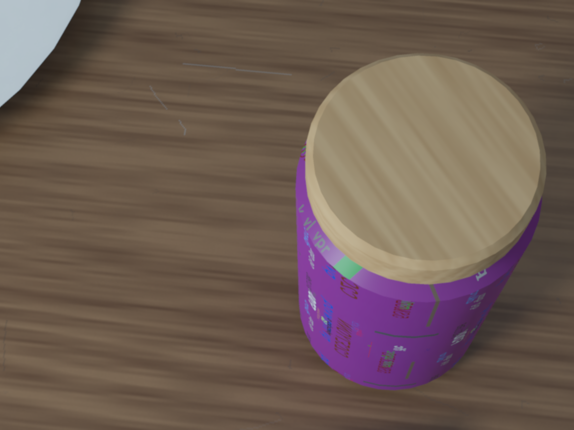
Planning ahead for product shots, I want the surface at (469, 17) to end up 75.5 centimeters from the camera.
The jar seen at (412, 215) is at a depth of 25.6 centimeters.
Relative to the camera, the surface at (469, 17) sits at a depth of 43.7 centimeters.
